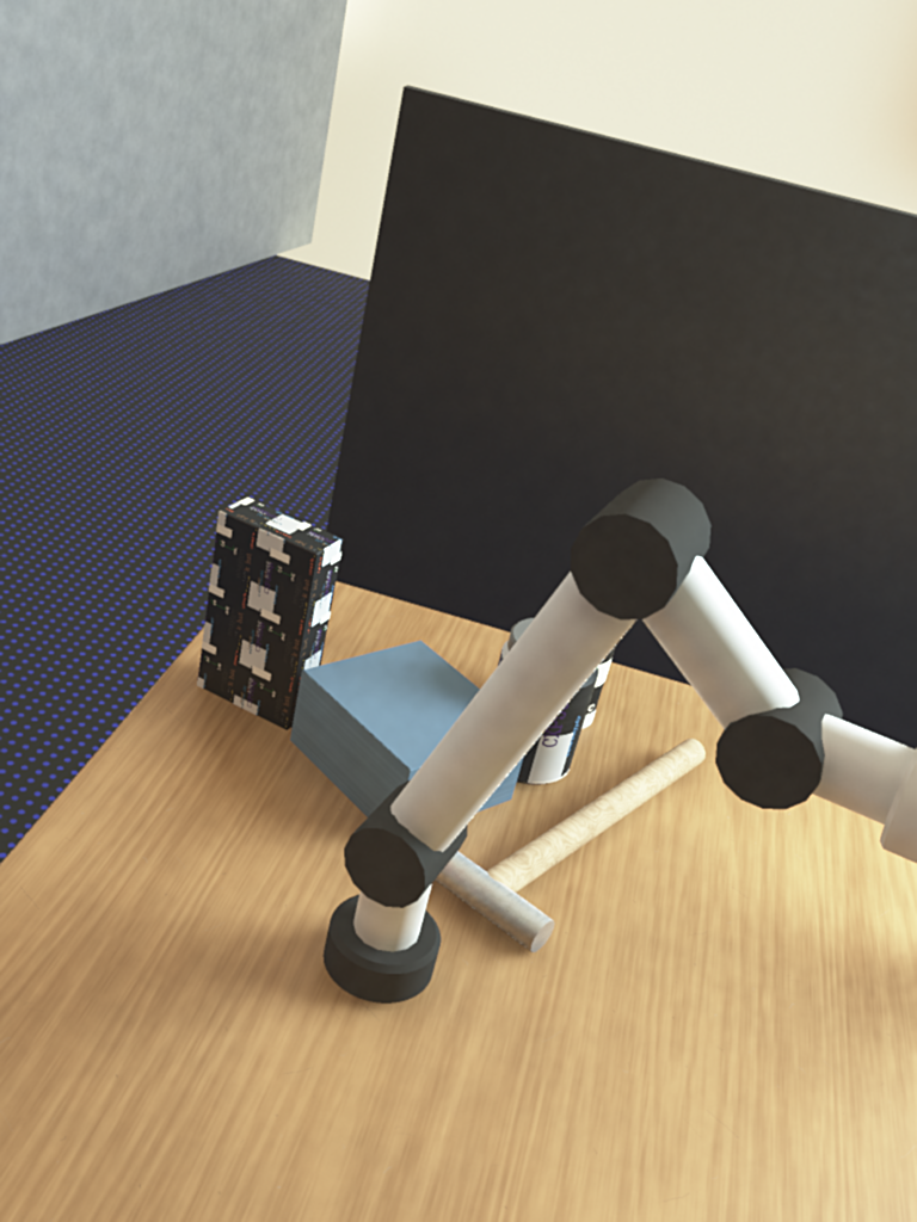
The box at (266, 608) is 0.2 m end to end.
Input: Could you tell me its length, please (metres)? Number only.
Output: 0.2
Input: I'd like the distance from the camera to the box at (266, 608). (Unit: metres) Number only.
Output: 1.204
